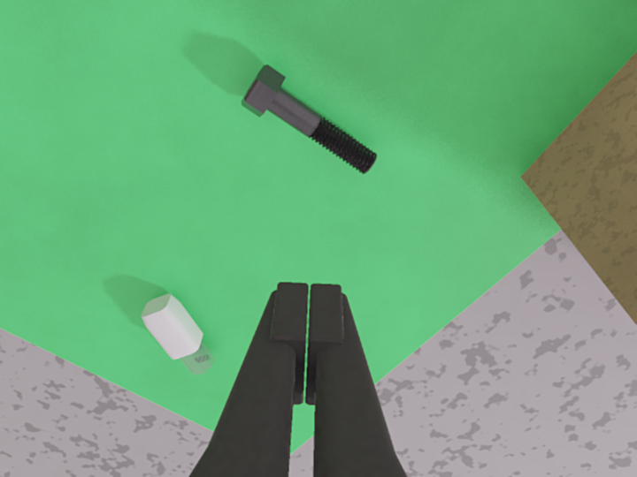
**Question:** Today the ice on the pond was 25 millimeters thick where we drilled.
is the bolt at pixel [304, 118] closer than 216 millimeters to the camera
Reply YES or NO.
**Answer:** YES.

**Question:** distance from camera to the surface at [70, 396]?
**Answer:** About 281 millimeters.

